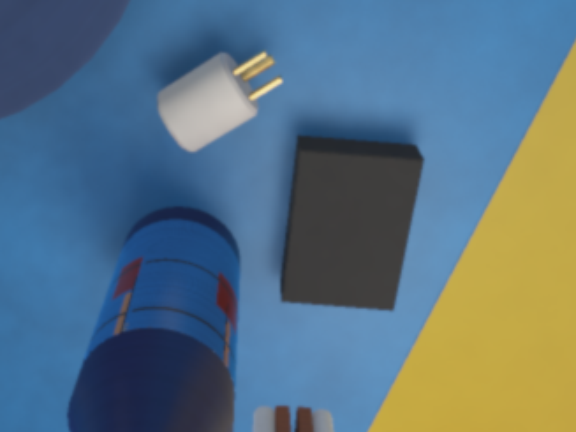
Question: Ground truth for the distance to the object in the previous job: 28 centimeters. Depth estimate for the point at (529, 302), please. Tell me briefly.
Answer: Maybe 116.5 centimeters.

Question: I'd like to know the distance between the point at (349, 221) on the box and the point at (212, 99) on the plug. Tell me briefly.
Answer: Roughly 8.7 centimeters.

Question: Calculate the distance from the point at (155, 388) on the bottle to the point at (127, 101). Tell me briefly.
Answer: I'd say 14.8 centimeters.

